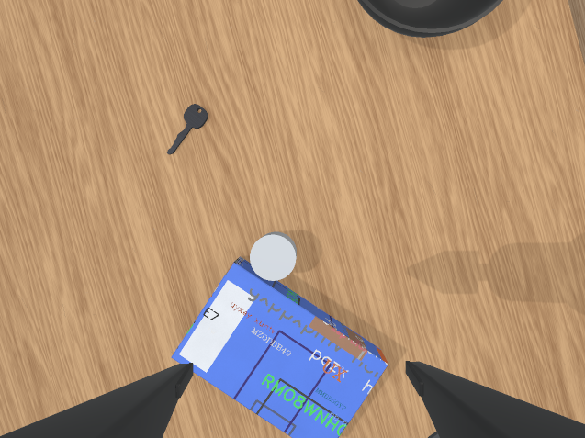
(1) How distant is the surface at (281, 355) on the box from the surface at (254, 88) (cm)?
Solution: around 23.2 centimeters
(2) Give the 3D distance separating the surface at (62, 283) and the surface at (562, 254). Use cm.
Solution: around 45.3 centimeters
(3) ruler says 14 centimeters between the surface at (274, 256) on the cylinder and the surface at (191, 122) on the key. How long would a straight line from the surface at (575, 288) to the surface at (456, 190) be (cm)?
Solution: around 13.5 centimeters
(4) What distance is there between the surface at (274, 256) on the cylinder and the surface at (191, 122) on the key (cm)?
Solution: 14 centimeters
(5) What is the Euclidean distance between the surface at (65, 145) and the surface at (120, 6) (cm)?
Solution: around 13.3 centimeters
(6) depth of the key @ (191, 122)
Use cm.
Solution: around 33.1 centimeters
